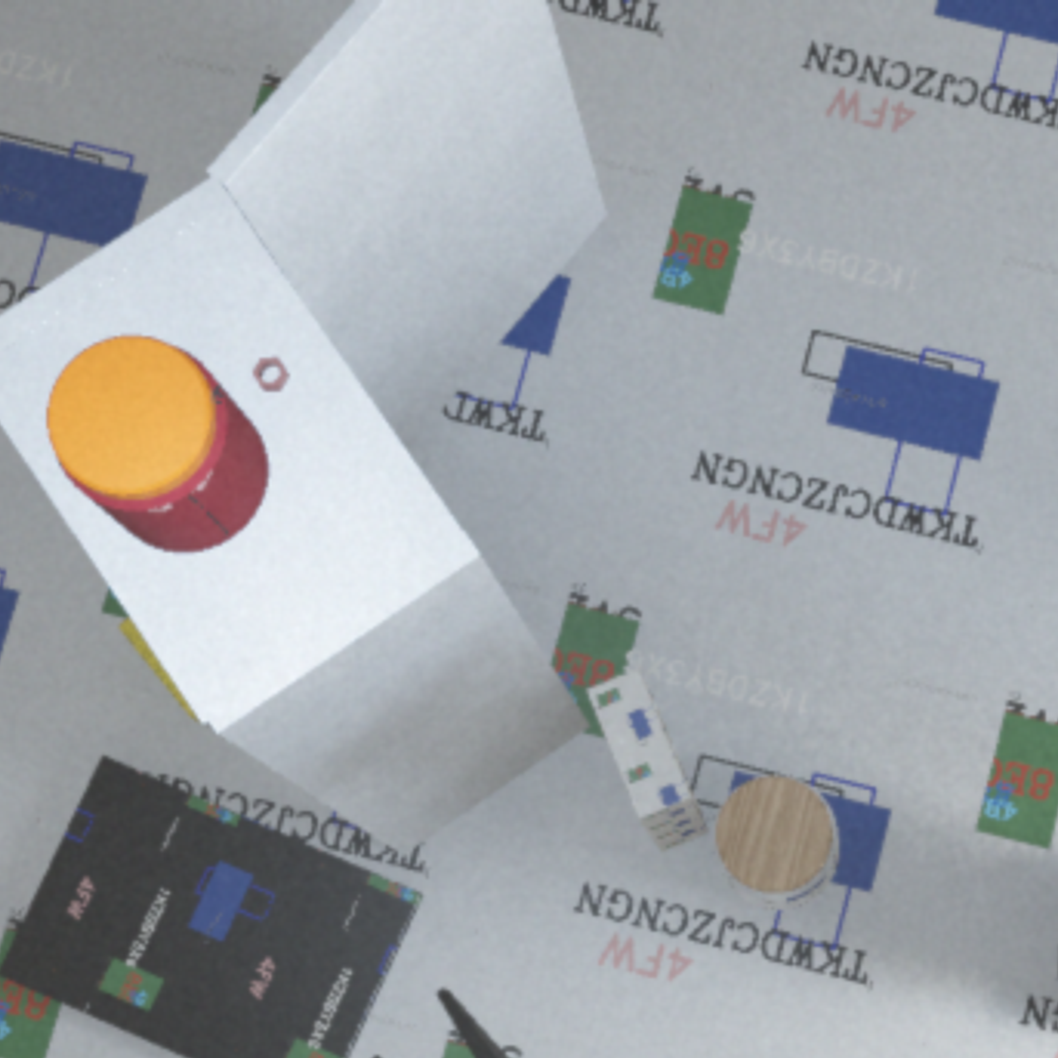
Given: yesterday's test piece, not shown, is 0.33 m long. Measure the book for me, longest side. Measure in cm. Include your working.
Depth ≈ 188.6 cm
Opposite edges: (52, 864), (370, 1005)
Span in the image = √((370 − 52)² + (1005 − 864)²) = 348 px
Focal length ≈ 2680 px
True span = depth × span in the image ÷ focal length = 188.6 × 348 ÷ 2680 = 24.5 cm
